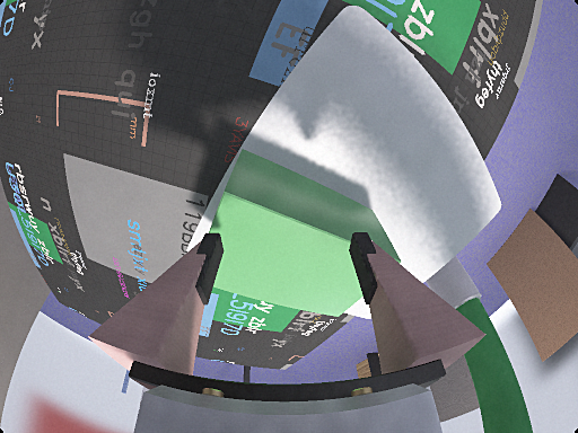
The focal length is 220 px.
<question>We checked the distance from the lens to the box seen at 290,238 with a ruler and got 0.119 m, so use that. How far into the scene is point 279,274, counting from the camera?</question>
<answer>0.136 m.</answer>
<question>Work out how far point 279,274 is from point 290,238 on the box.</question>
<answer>0.031 m.</answer>
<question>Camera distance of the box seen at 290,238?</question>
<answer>0.119 m.</answer>
